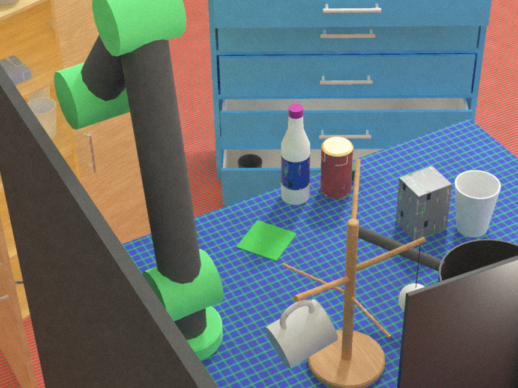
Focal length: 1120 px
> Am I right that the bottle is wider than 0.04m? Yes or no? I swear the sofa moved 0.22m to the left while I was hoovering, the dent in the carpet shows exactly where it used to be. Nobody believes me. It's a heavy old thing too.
yes
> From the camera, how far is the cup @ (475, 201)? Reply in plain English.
That's 2.2m.
